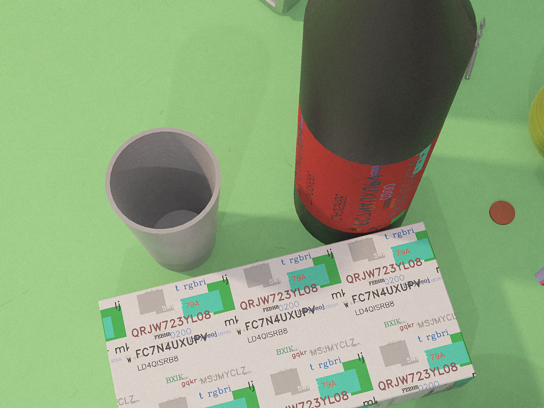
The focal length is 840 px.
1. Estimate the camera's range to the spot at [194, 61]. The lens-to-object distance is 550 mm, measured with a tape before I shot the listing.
550 mm
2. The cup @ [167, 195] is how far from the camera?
around 488 mm
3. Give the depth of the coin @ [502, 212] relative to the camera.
around 508 mm
